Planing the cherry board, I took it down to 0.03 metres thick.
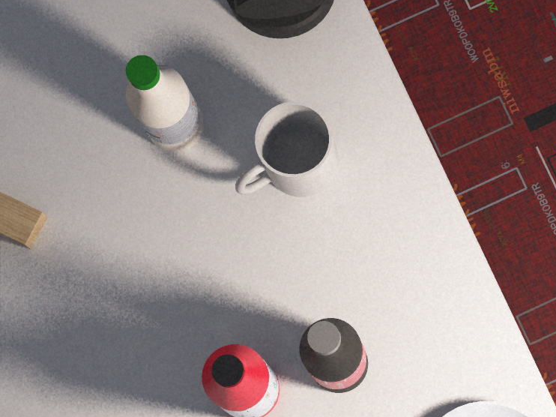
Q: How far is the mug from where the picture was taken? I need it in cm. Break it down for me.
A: Actual size ≈ 8.7 cm
Opposite edges: (255, 147), (337, 151)
Size in pixels = sqrt((337 - 255)^2 + (151 - 147)^2) = 82 px
Focal length ≈ 2100 px
Distance = focal length * actual size / size in pixels = 2100 * 8.7 / 82 = 222.8 cm
